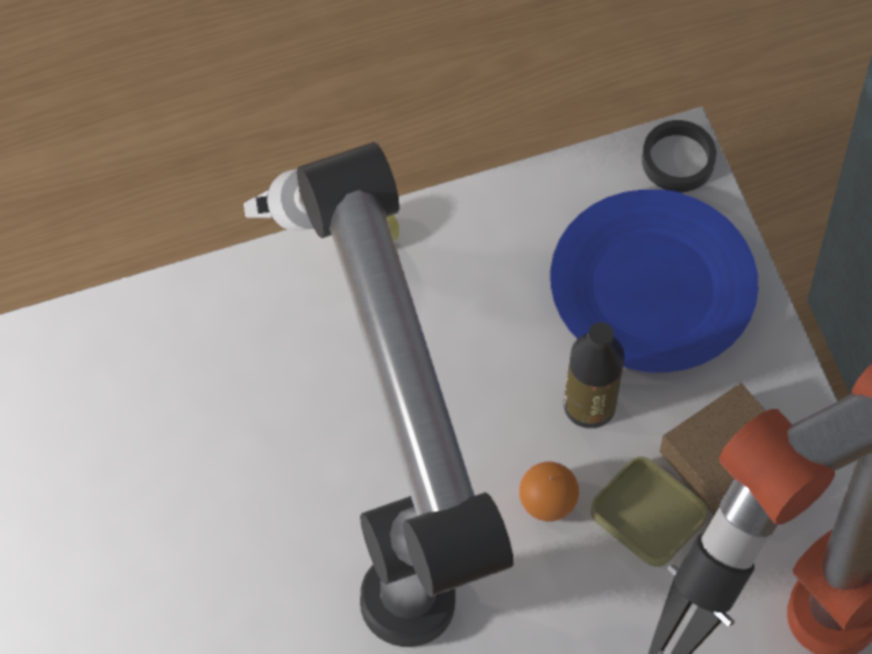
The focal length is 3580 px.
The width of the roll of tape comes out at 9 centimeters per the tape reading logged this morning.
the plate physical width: 25 centimeters
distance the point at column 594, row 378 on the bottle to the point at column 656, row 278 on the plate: 25 centimeters
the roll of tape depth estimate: 440 centimeters
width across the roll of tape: 9 centimeters
